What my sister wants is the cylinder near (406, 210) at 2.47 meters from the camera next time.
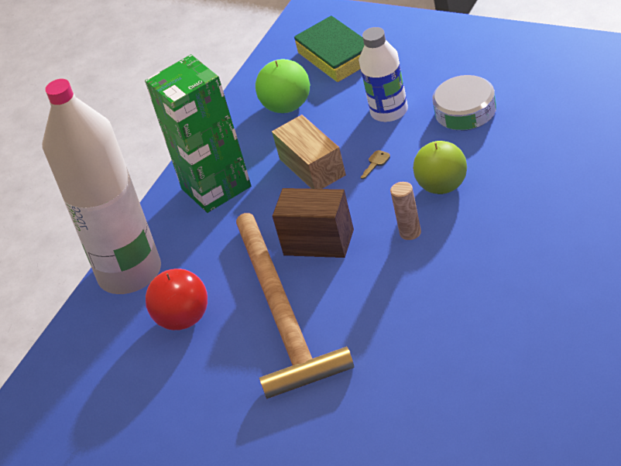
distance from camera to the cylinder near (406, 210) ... 1.92 meters
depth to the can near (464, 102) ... 2.08 meters
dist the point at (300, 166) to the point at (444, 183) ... 0.21 meters
